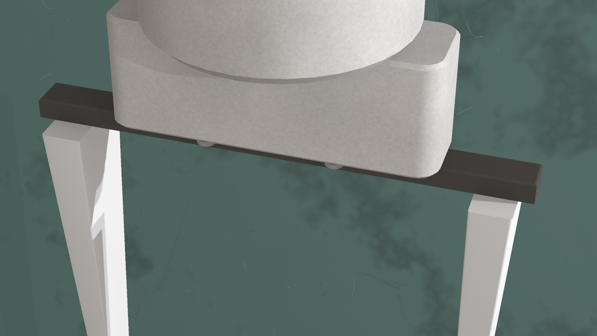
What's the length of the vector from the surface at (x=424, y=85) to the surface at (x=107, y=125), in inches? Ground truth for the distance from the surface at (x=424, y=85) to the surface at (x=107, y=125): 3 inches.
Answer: 3
